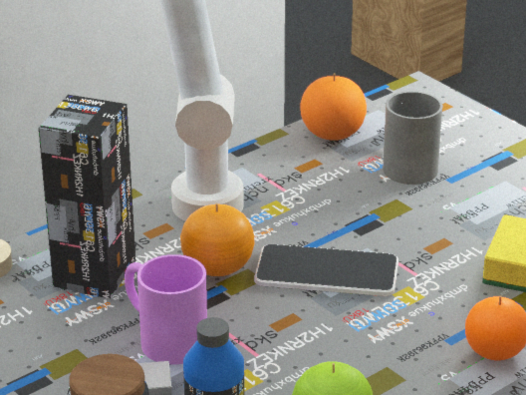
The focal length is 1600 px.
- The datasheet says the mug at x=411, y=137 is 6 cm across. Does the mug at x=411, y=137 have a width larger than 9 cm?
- No.
